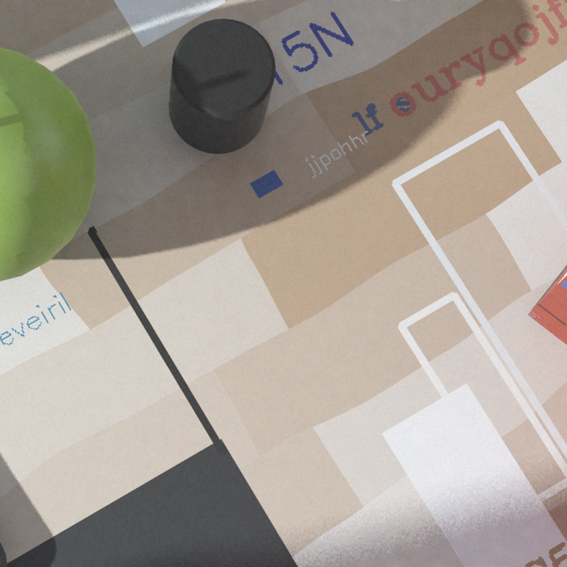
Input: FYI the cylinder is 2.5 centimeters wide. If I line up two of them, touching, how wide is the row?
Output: 5 centimeters
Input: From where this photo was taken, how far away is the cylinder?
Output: about 46.8 centimeters
